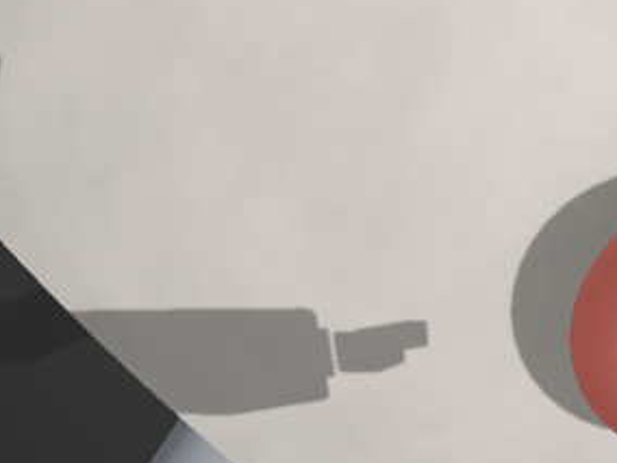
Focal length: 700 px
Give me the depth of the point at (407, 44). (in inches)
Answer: 8.8 inches
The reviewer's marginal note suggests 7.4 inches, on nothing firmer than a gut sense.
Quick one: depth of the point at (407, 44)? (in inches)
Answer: 8.8 inches
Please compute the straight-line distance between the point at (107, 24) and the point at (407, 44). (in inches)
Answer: 4.5 inches
